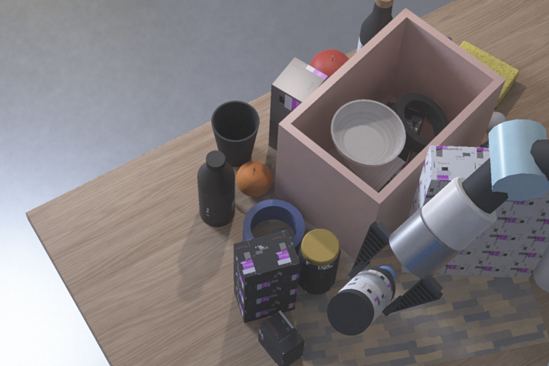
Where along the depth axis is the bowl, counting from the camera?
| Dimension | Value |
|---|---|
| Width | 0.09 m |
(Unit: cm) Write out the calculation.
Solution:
Physical size = 9.0 cm (from the question)
Edges: (331, 133), (405, 133)
Size in the image = 405 - 331 = 74 px
Focal length ≈ 1100 px
Distance from the camera = focal length · physical size / size in the image = 1100 · 9.0 / 74 = 133.8 cm
